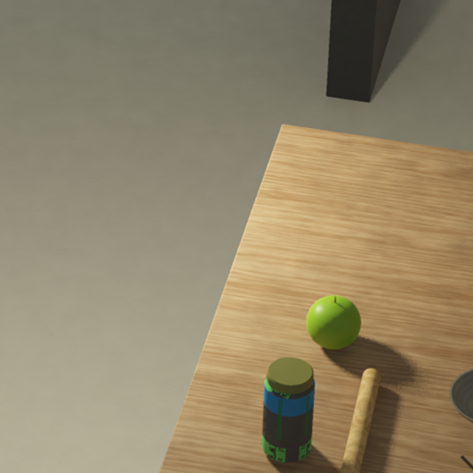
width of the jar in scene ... 6 cm
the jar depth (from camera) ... 299 cm
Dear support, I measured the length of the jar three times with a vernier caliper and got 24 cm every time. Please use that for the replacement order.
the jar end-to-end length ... 24 cm
